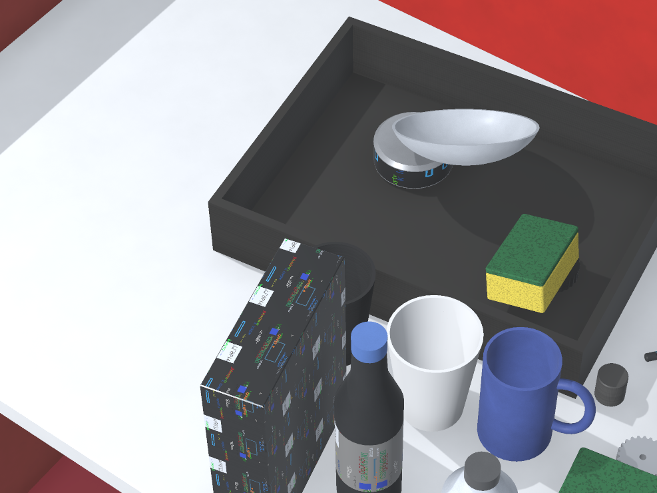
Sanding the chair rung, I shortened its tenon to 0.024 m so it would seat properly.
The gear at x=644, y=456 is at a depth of 1.61 m.
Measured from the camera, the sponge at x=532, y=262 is 1.69 m away.
